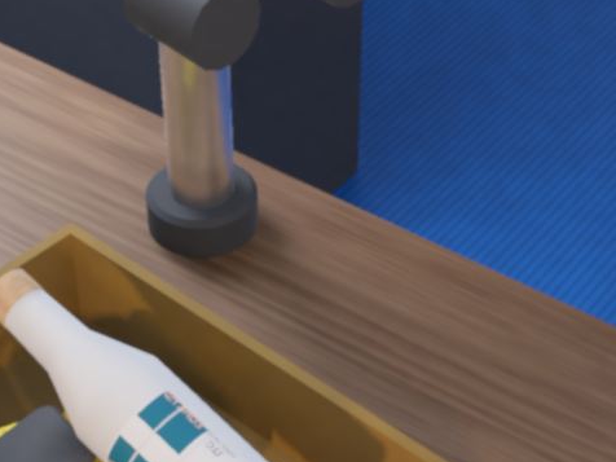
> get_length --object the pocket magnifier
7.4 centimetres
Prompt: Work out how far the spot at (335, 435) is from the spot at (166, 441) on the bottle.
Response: about 13.9 centimetres

